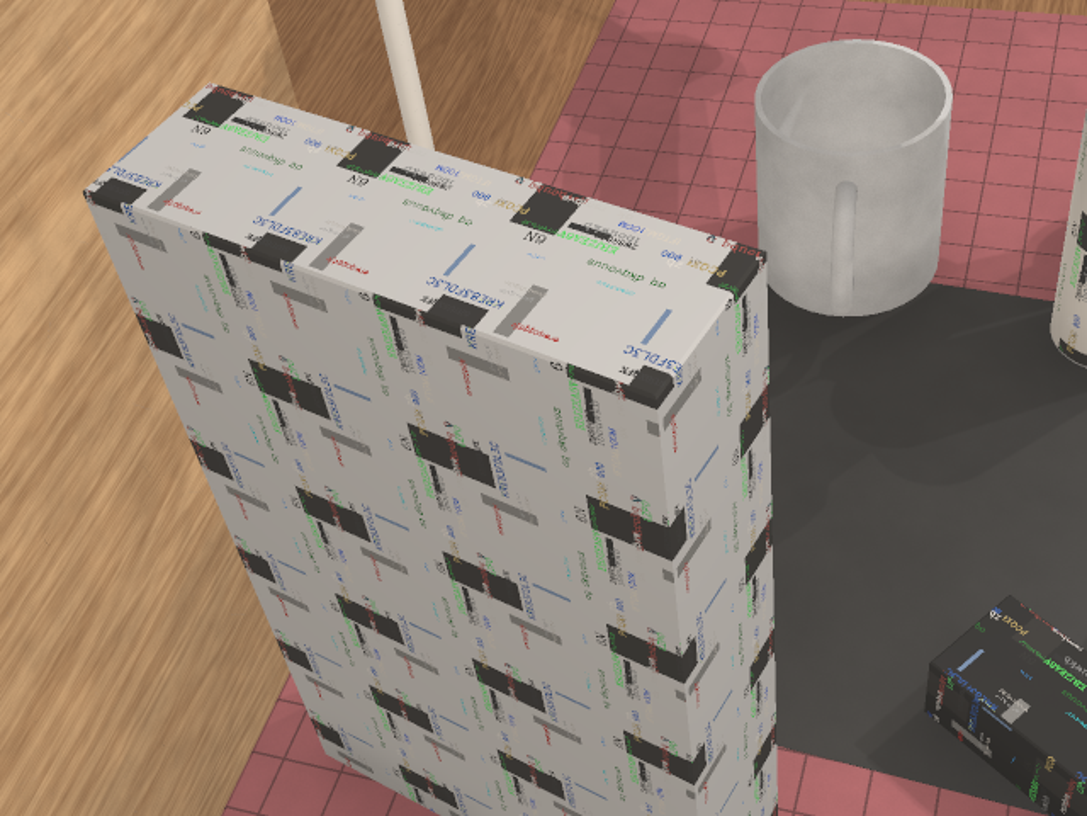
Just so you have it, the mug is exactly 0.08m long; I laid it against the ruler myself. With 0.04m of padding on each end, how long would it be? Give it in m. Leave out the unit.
0.16
